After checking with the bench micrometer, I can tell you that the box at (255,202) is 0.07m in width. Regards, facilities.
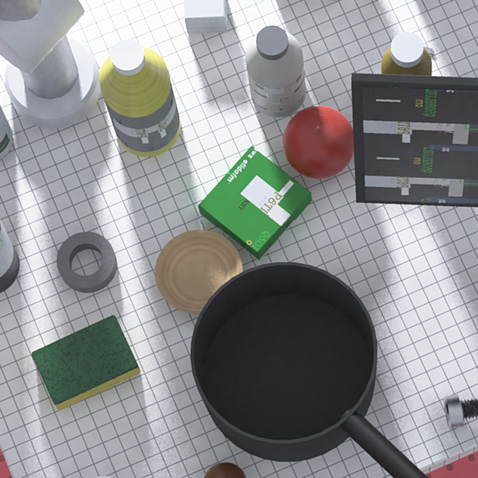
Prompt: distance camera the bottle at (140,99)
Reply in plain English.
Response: The z-distance from the camera to the bottle at (140,99) is 1.87m.

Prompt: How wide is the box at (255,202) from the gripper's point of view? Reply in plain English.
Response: Measured across, the box at (255,202) comes to 0.07m.

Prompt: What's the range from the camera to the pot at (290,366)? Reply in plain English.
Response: The pot at (290,366) has a depth from the camera of 1.93m.

